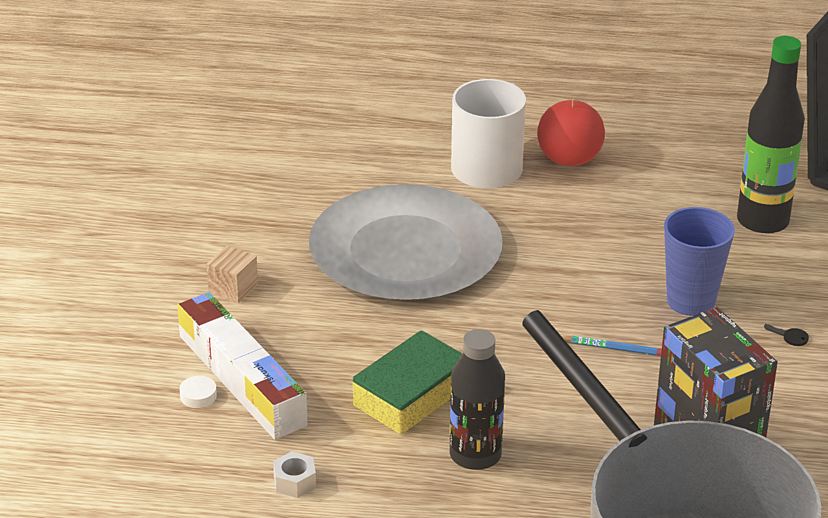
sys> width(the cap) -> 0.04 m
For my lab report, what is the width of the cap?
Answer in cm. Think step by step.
Real size = 4.0 cm (your figure)
Answer: 4.0 cm
